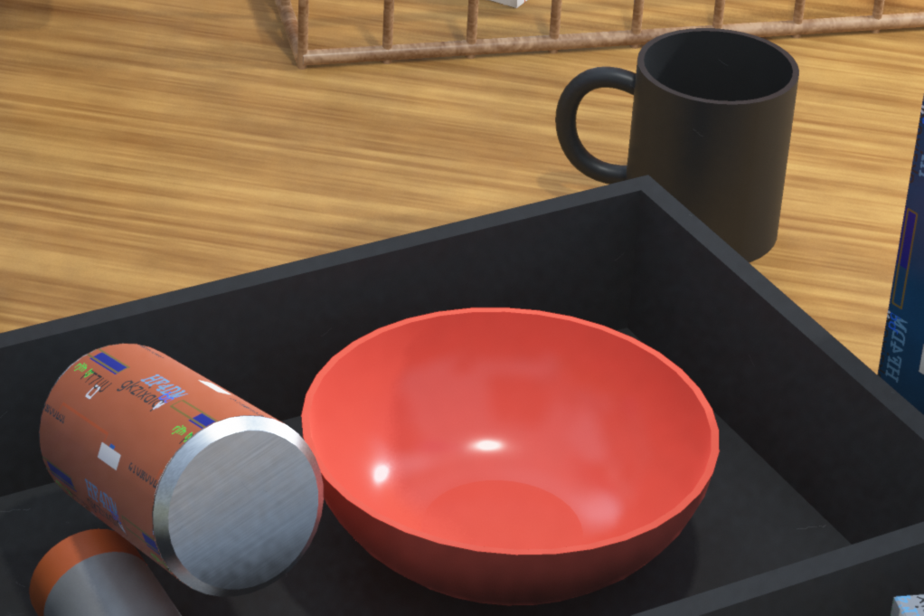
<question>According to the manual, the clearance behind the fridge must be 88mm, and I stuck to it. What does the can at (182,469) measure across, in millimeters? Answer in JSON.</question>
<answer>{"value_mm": 64}</answer>
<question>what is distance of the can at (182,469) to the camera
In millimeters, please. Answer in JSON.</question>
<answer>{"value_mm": 898}</answer>
